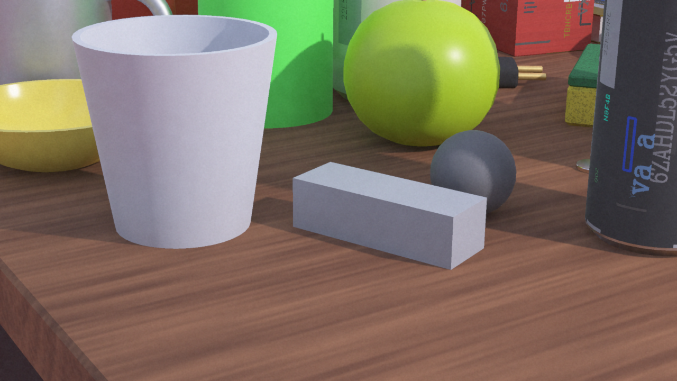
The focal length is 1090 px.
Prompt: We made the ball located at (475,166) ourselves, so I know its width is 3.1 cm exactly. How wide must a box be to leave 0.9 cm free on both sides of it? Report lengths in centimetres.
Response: 4.9

